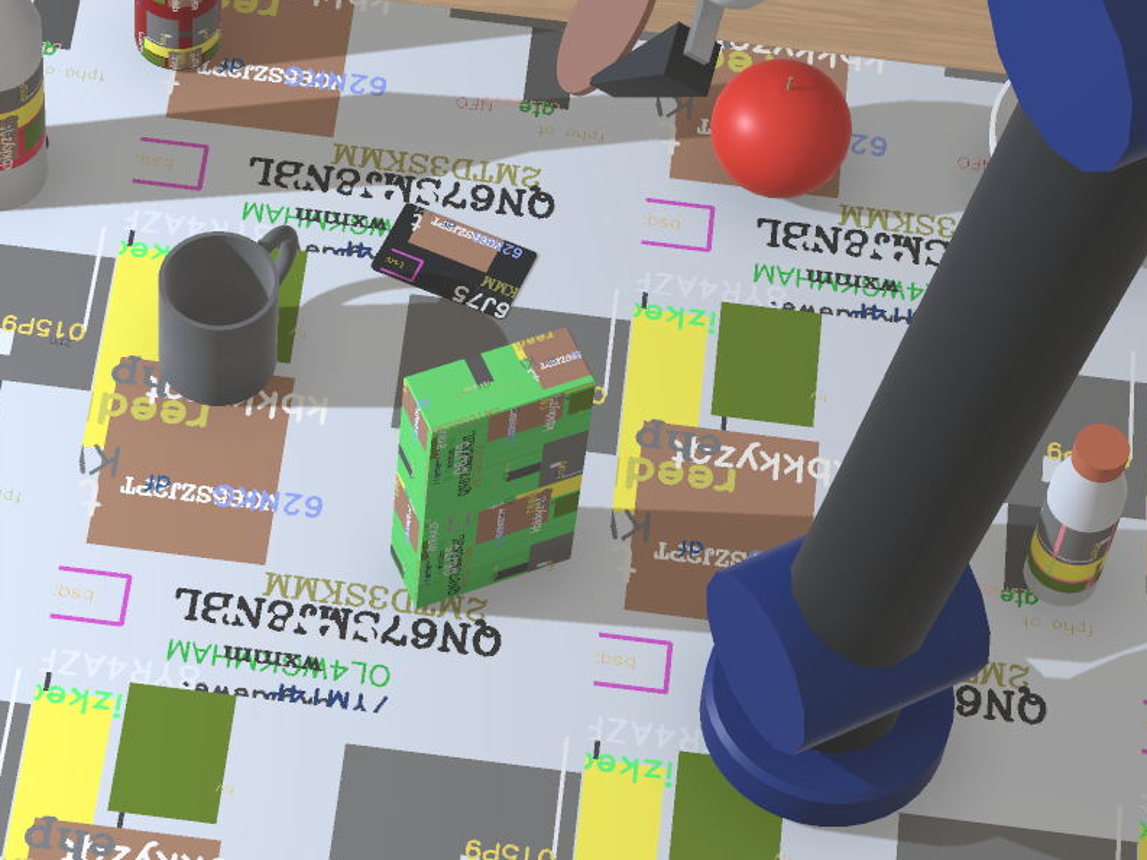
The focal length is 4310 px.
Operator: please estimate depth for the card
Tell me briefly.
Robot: Estimated at 2.55m.
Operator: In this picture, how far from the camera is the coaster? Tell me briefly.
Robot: Close to 2.28m.
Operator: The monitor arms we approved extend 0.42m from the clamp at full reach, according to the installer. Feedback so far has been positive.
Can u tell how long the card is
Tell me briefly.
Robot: 0.09m or so.
